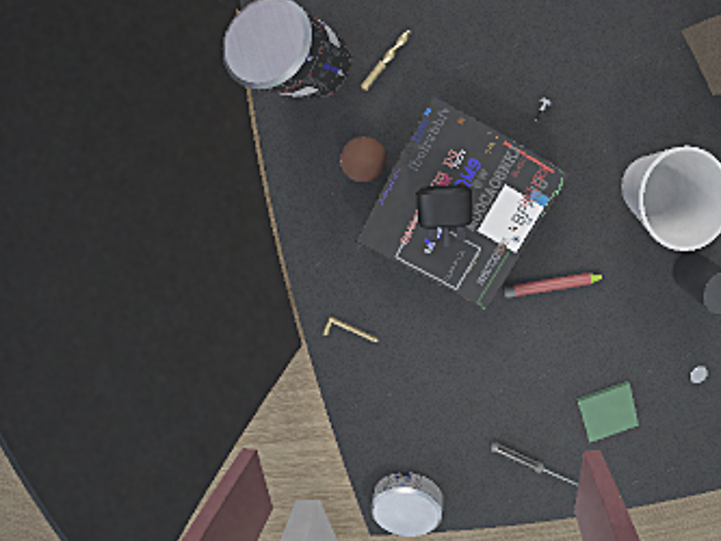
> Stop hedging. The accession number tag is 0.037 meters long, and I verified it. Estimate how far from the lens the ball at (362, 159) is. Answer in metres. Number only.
0.38
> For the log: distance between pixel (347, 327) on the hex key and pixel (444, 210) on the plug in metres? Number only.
0.181
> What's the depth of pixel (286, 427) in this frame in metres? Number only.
1.412
